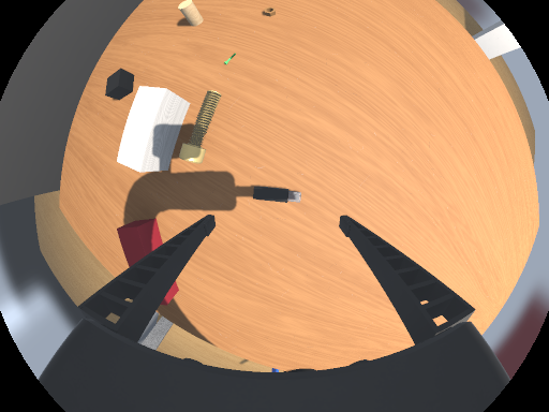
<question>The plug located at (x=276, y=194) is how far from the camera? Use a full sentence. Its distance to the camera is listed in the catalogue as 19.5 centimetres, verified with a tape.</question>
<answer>Measured from the camera, the plug located at (x=276, y=194) is 19.5 centimetres away.</answer>
